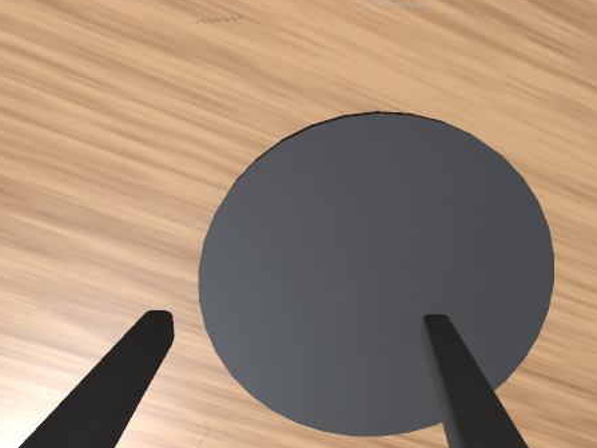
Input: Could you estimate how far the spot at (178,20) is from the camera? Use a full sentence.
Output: The spot at (178,20) is at a depth of 10.7 cm.
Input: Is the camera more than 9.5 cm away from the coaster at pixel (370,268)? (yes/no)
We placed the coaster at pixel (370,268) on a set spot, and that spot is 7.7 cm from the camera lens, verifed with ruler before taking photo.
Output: No
